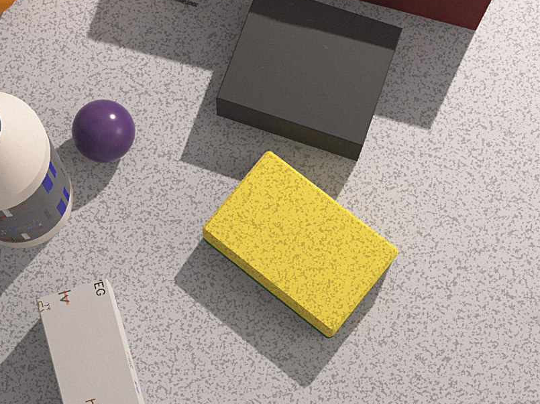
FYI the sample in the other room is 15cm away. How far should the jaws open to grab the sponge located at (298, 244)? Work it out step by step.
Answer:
Depth ≈ 66.9 cm
Edge pixels: (262, 287), (333, 199)
Apparent size = √((333 - 262)² + (287 - 199)²) = 113 px
Focal length ≈ 1100 px
Real size = depth · apparent size / focal length = 66.9 · 113 / 1100 = 6.9 cm
